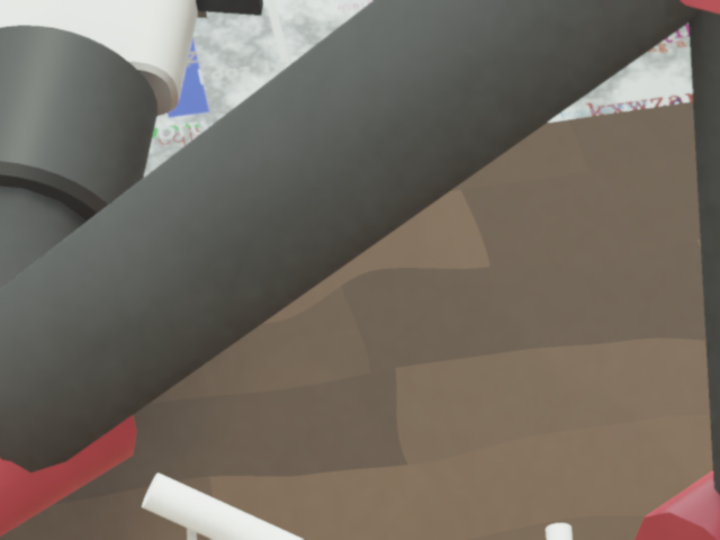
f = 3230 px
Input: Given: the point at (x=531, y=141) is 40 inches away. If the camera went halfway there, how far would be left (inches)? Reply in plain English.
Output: It works out to 20 inches.
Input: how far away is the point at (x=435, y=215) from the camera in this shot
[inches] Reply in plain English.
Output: The camera is 39.2 inches from the point at (x=435, y=215).
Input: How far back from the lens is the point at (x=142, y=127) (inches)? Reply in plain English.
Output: Depth: 33.8 inches.
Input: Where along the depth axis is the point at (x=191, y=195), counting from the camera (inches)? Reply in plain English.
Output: 29 inches.
